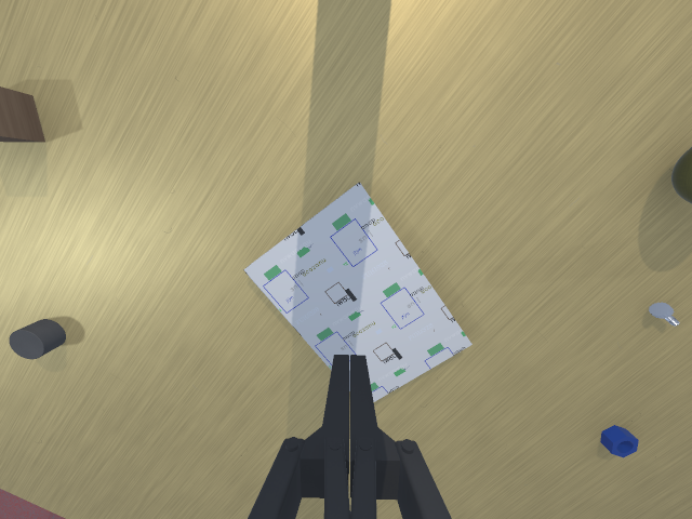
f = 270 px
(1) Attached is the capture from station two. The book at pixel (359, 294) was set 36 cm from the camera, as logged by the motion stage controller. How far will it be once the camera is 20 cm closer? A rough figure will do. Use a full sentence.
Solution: Going by the figure you gave, it's 16 cm.
